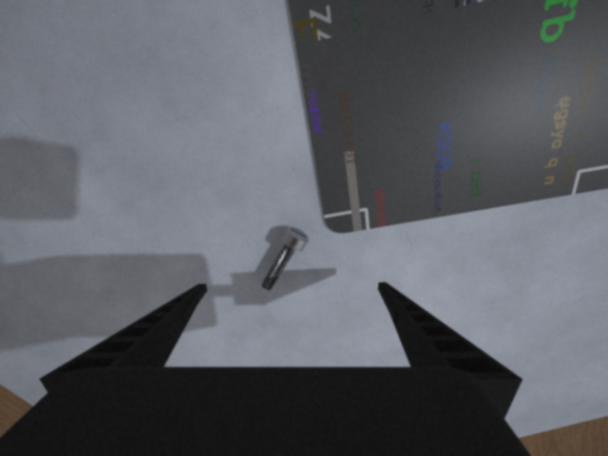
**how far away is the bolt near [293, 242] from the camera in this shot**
12.7 centimeters

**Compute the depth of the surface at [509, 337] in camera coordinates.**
17 centimeters

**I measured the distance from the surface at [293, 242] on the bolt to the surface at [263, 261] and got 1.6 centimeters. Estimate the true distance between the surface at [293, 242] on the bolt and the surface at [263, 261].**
1.6 centimeters

